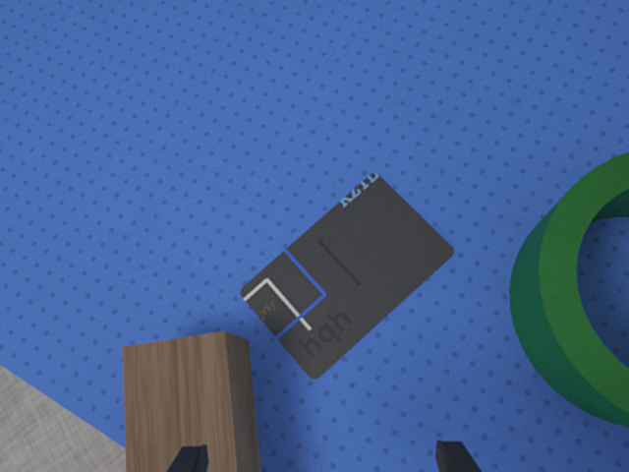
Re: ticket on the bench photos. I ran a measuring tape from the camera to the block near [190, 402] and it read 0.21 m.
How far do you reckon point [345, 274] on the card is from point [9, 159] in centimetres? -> It comes to 19.2 cm.
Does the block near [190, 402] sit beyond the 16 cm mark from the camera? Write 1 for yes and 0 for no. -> 1
